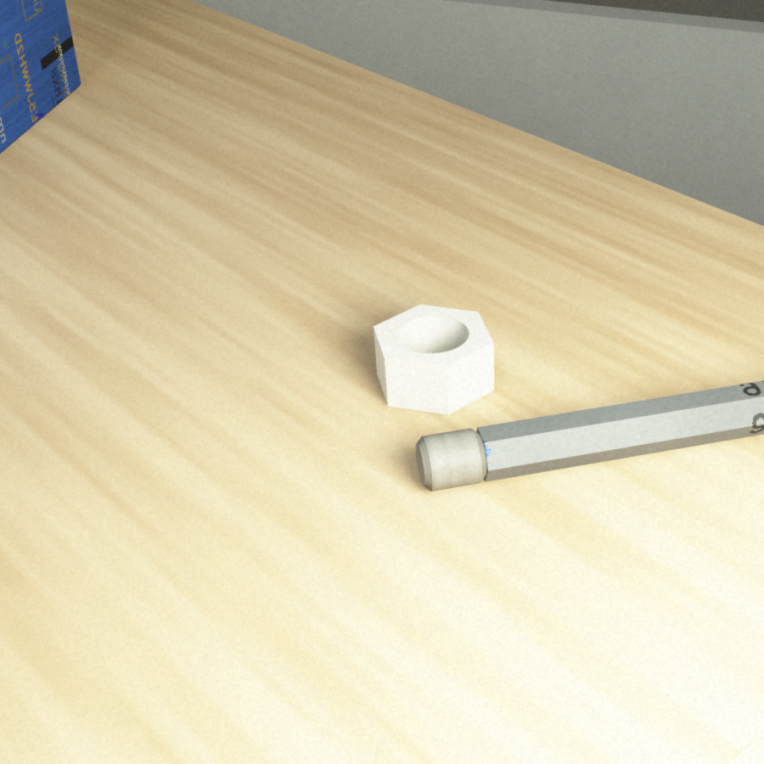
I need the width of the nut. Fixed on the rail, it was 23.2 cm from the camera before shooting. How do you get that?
Distance from the camera = 23.2 cm (your figure)
Edges: (376, 359), (493, 359)
Size in pixels = 493 − 376 = 117 px
Focal length ≈ 1330 px
Physical size = distance from the camera × size in pixels / focal length = 23.2 × 117 / 1330 = 2.0 cm
